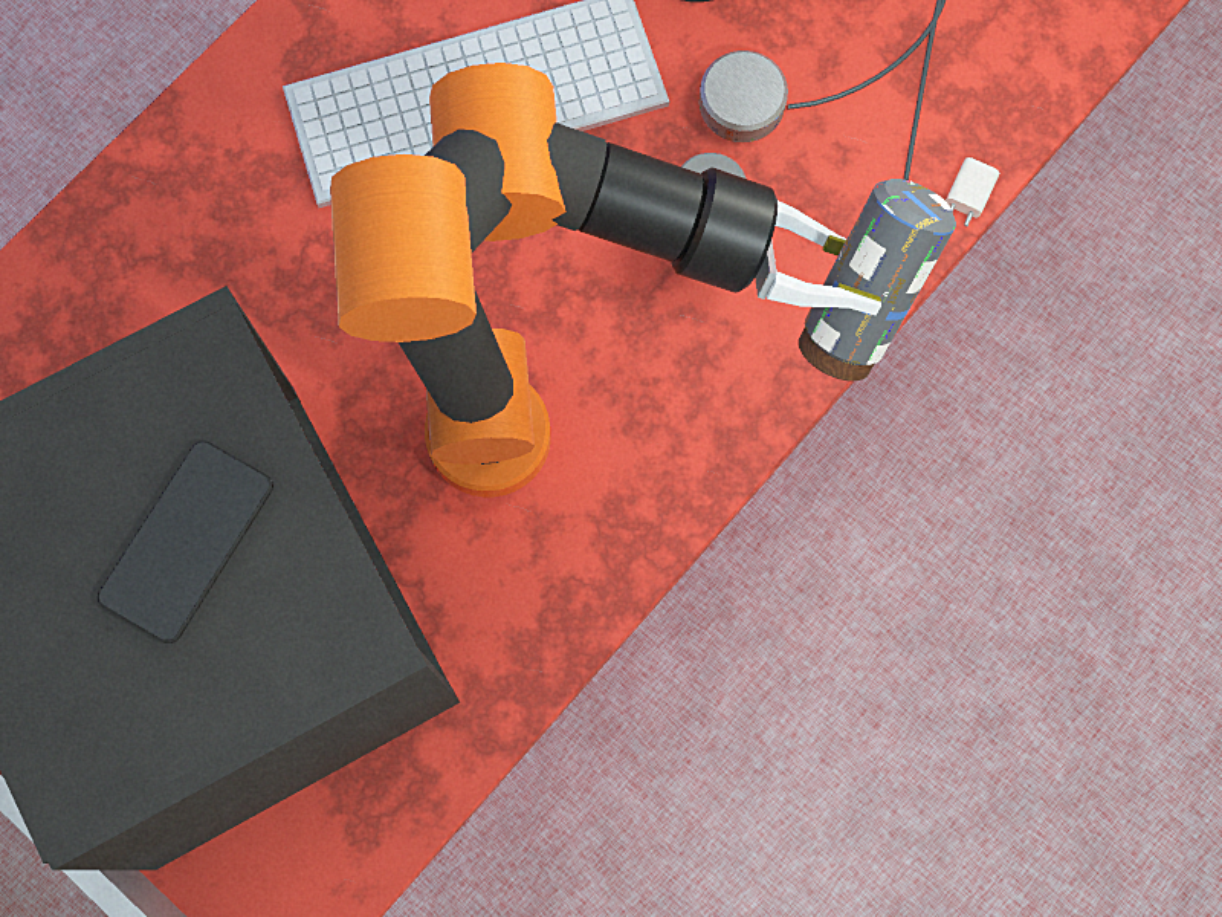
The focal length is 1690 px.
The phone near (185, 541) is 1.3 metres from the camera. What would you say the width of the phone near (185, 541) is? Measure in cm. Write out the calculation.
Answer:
Depth ≈ 130.0 cm, as given
Edges: (147, 517), (223, 565)
Size in pixels = √((223 - 147)² + (565 - 517)²) = 90 px
Physical size = depth × size in pixels / focal length = 130.0 × 90 / 1690 = 6.9 cm
